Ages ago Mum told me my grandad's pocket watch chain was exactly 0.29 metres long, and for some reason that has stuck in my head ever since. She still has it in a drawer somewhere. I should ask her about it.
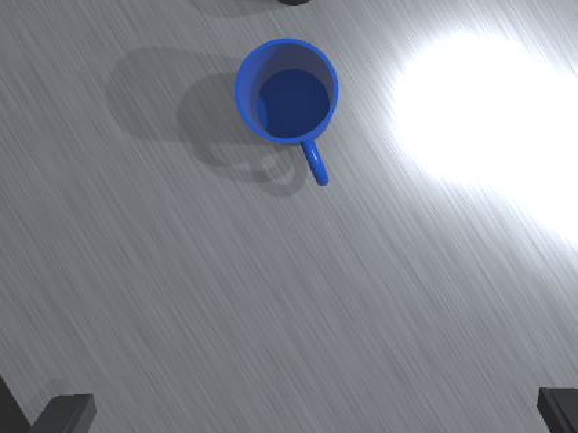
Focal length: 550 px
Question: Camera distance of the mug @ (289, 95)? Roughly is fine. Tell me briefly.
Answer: Close to 0.47 metres.

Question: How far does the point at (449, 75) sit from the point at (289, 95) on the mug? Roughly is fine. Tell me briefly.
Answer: ~0.14 metres

